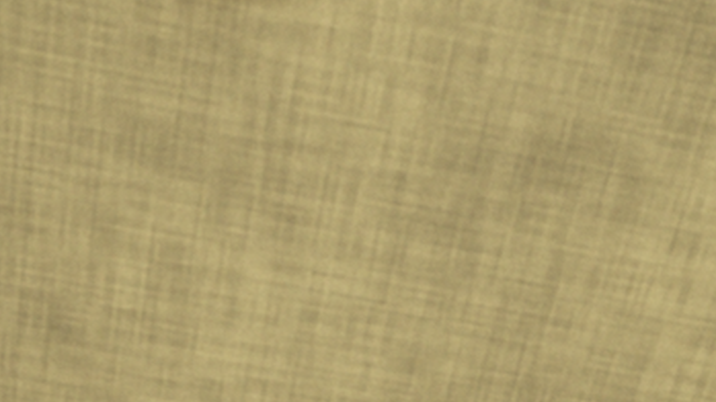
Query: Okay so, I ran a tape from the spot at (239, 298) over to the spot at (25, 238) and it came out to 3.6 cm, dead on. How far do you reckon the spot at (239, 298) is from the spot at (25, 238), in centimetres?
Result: 3.6 centimeters.
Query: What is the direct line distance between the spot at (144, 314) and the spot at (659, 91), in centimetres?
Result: 9.2 centimeters.
